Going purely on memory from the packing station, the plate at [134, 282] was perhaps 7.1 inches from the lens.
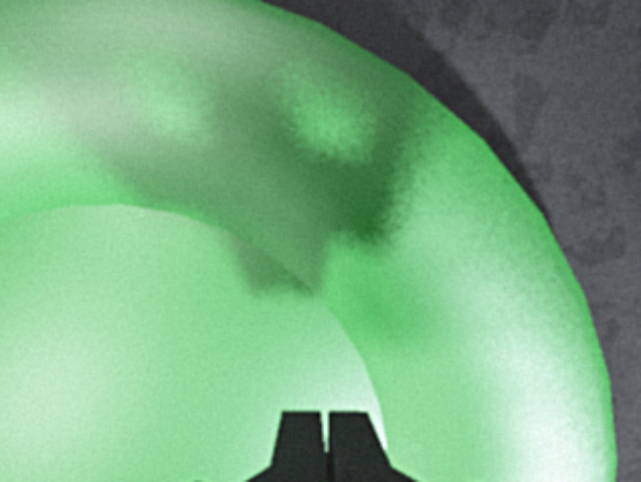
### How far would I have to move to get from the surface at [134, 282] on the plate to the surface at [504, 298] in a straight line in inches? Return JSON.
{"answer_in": 3.2}

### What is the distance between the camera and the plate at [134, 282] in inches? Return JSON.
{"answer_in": 5.9}

